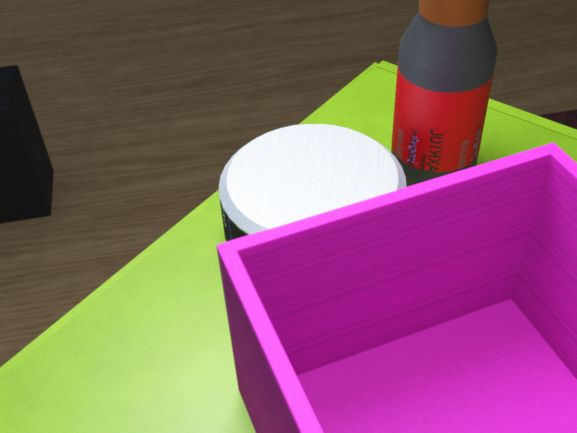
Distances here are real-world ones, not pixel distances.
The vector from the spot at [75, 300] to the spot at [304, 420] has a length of 66.3 inches.
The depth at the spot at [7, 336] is 67 inches.
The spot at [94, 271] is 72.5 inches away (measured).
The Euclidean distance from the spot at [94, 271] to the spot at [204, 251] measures 61.9 inches.
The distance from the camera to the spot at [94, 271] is 72.5 inches.
